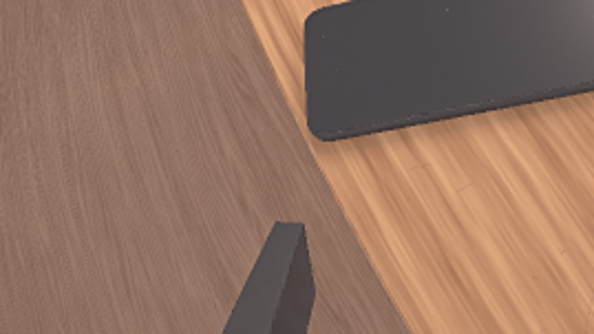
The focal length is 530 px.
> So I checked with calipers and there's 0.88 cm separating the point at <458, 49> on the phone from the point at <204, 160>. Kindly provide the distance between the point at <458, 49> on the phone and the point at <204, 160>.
Roughly 95.4 cm. The 0.88 cm figure must have the wrong number or unit.
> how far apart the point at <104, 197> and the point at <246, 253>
About 42.1 cm apart.
